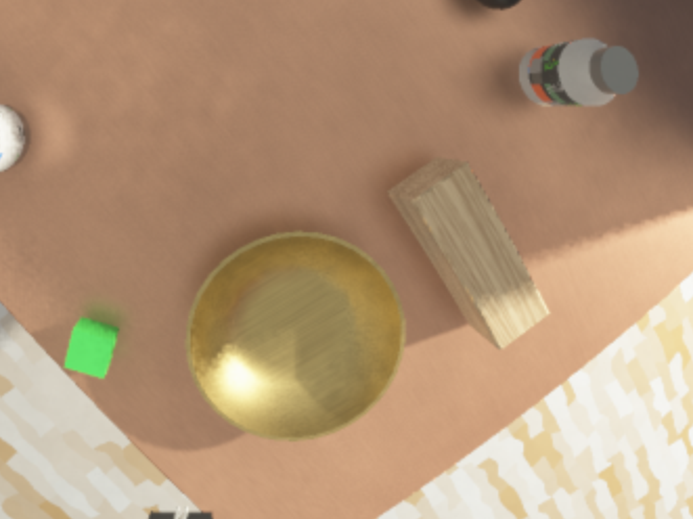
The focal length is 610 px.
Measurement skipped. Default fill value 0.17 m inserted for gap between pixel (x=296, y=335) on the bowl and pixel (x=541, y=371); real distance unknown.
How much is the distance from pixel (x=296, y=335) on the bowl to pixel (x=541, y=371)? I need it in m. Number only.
0.211

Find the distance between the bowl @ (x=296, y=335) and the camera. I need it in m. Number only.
0.432

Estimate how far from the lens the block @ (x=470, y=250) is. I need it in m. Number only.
0.387

